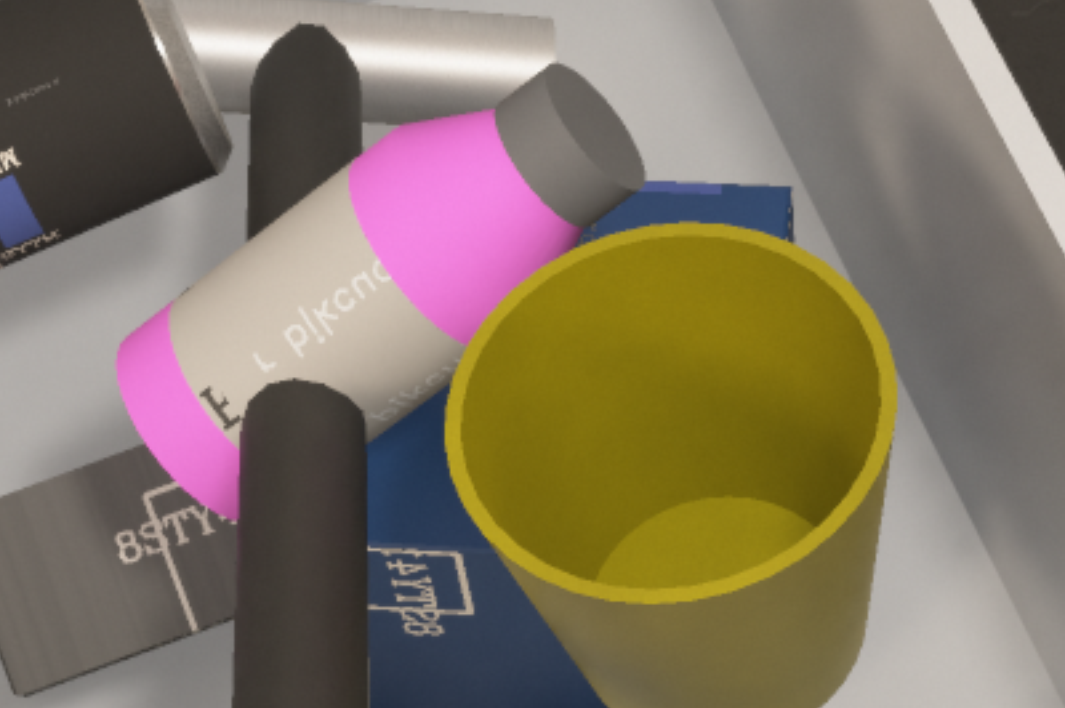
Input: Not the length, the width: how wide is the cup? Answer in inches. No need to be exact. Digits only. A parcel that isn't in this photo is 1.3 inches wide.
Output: 3
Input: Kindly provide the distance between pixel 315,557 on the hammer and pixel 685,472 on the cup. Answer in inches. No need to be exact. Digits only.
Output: 4
